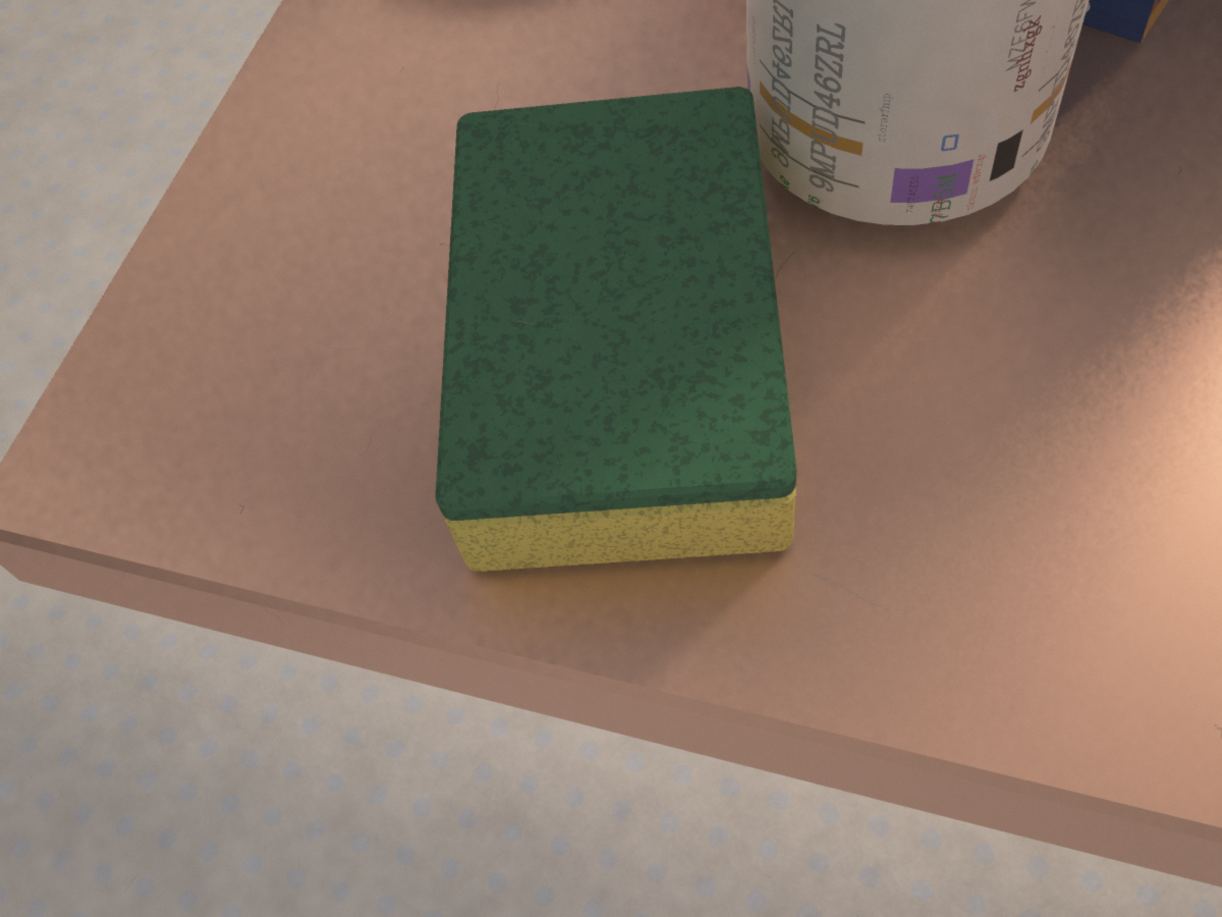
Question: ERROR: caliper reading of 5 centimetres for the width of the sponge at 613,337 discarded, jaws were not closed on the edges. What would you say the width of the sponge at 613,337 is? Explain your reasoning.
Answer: Distance from the camera ≈ 24.0 cm
Endpoints: (444, 348), (778, 316)
Apparent size = √((778 − 444)² + (348 − 316)²) = 336 px
Focal length ≈ 1220 px
True size = distance from the camera × apparent size ÷ focal length = 24.0 × 336 ÷ 1220 = 6.6 cm
